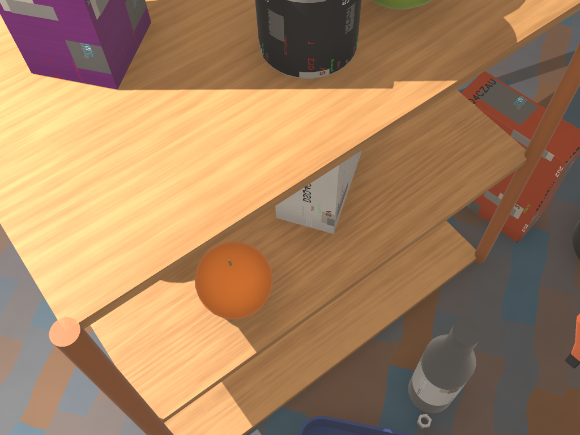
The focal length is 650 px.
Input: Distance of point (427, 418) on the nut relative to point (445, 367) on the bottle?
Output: approx. 15.8 cm
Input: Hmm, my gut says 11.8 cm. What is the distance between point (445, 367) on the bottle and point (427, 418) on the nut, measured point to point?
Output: approx. 15.8 cm
